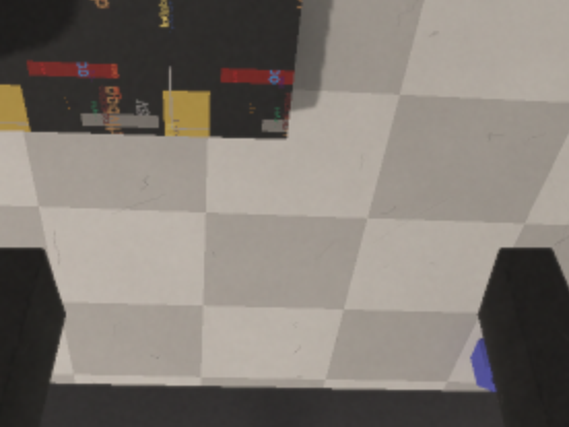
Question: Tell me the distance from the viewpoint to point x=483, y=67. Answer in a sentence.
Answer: Its depth is about 21.2 centimeters.

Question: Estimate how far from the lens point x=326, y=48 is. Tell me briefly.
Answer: Somewhere near 20.5 centimeters.

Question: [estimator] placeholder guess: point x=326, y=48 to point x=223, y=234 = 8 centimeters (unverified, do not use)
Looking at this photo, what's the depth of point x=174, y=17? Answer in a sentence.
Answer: That's 18.1 centimeters.

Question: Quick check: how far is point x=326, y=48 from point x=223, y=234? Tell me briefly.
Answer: About 8.7 centimeters, straight-line.

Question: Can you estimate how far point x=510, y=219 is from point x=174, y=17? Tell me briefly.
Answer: Just about 14.4 centimeters.

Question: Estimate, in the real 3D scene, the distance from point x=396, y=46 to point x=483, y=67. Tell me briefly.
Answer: Looks like 2.7 centimeters.

